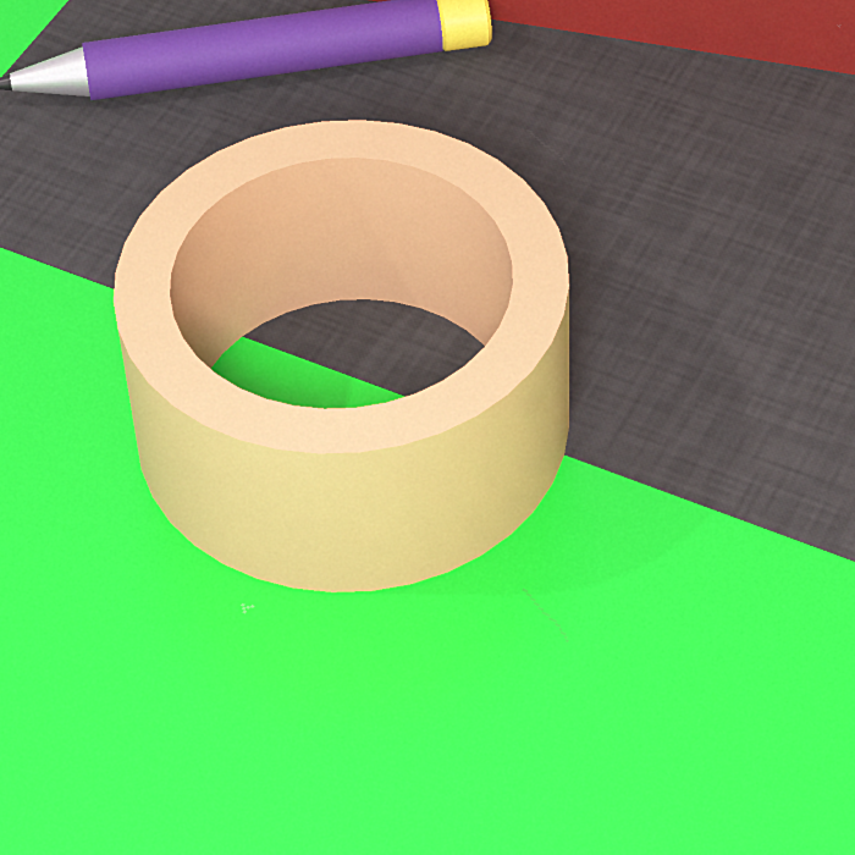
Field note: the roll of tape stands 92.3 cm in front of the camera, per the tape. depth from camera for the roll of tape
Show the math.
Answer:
Depth ≈ 92.3 cm (as stated)
Answer: 92.3 cm
